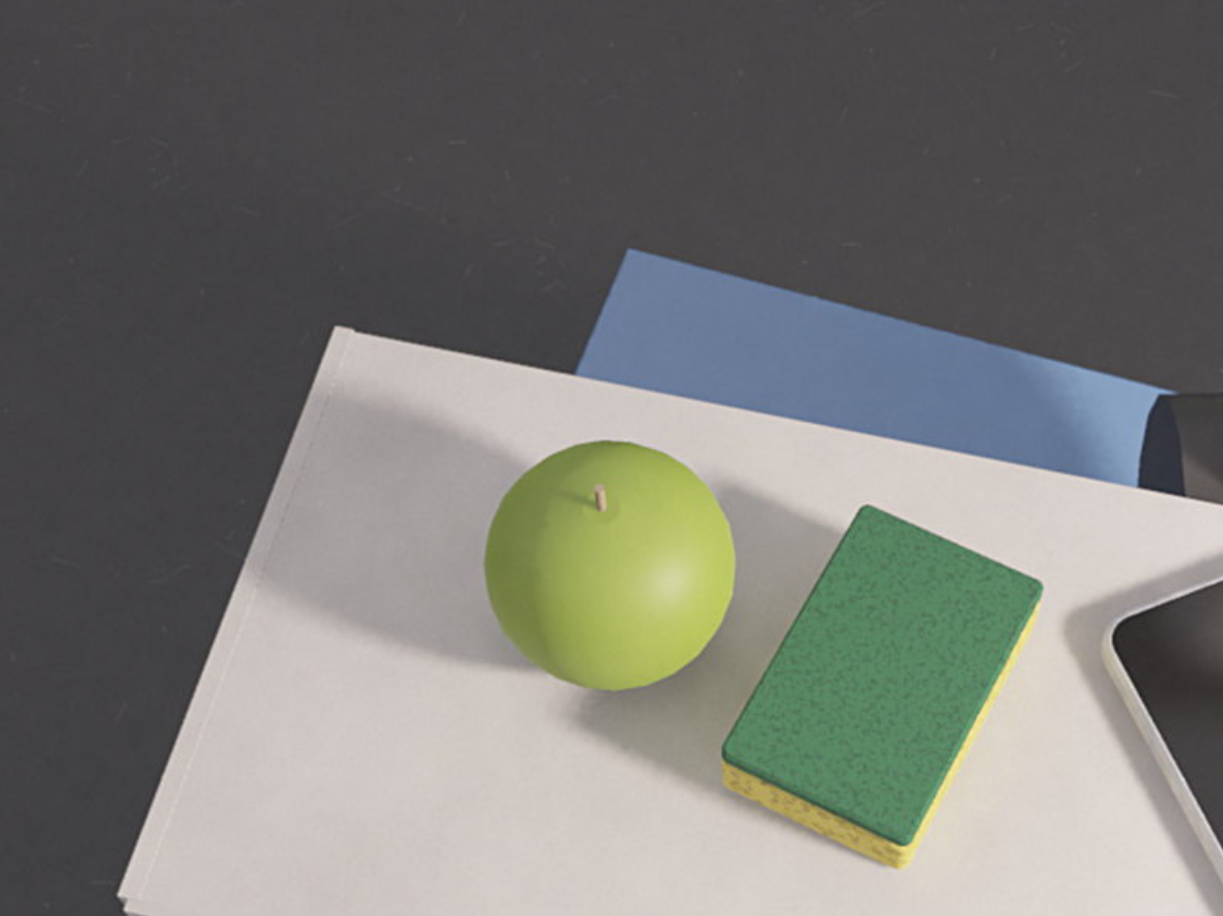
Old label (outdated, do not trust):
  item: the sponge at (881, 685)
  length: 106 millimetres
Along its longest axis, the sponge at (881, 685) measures 91 millimetres.
